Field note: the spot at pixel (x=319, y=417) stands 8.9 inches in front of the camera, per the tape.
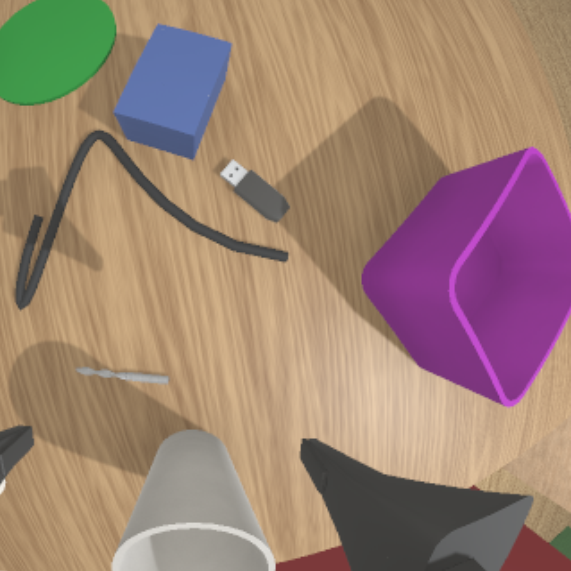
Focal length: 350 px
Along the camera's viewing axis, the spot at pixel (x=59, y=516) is 7.2 inches out.
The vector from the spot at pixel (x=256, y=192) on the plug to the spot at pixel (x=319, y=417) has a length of 6 inches.
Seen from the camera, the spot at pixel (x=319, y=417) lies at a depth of 8.9 inches.
